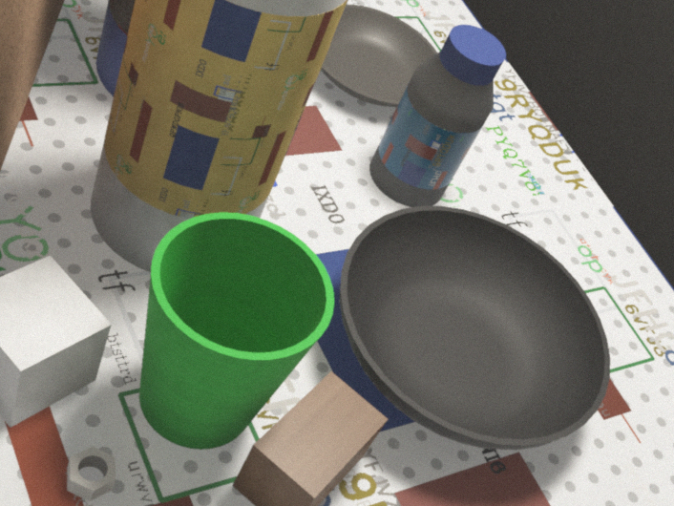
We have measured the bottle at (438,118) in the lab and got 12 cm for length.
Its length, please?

12 cm

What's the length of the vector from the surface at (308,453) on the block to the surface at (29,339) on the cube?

Around 13.1 cm

